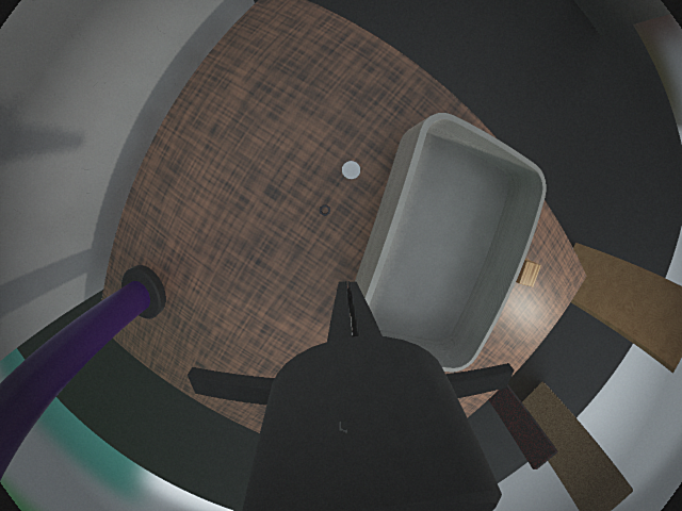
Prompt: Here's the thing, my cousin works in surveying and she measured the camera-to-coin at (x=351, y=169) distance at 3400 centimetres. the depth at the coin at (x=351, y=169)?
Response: About 30.4 centimetres, going by the photo. Is 3400 centimetres a typo?

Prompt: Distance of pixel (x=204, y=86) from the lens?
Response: 26 centimetres

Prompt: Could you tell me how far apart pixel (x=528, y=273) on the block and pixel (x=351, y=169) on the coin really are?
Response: 30.6 centimetres

